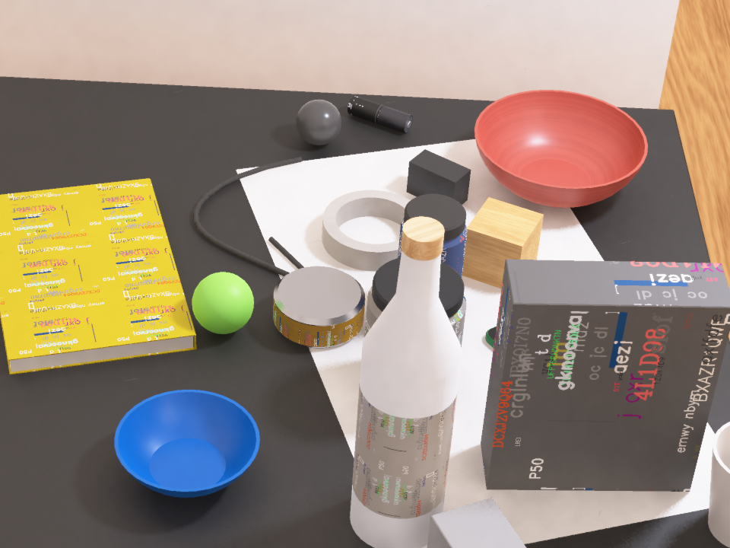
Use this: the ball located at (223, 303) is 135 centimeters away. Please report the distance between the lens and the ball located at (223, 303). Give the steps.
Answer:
Distance = 135.0 cm (your figure)
There's nothing to calculate: the depth is 135.0 cm.
